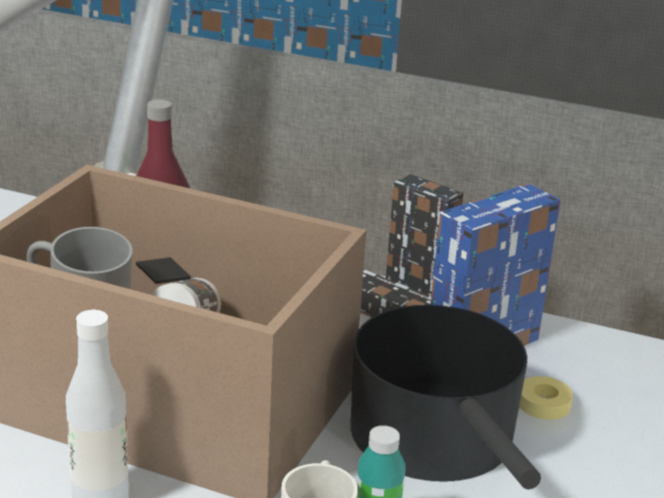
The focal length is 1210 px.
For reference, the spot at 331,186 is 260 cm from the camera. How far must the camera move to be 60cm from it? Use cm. 200cm
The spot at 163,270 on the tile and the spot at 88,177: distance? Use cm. 22cm
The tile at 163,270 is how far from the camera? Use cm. 190cm
